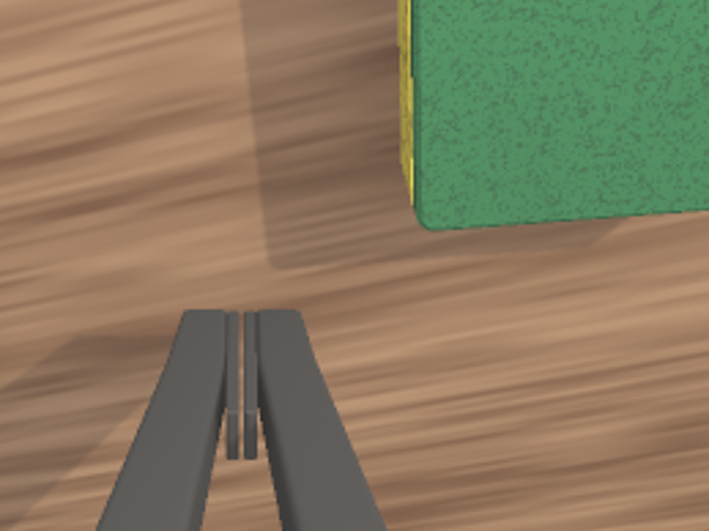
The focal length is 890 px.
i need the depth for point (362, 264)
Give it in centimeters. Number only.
19.9

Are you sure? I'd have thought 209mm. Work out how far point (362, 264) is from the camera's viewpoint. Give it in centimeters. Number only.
19.9

